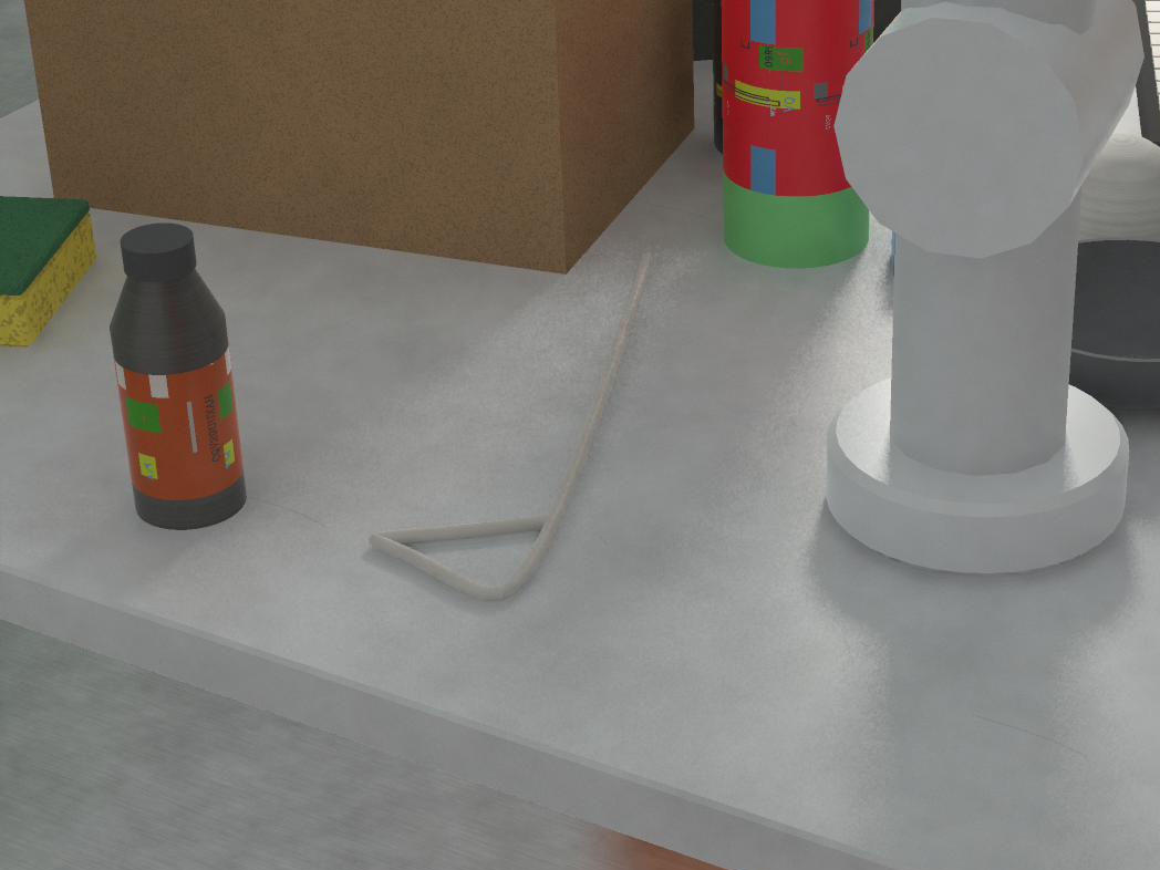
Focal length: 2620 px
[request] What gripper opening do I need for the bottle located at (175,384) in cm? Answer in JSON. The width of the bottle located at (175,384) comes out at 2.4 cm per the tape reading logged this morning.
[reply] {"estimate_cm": 2.4}
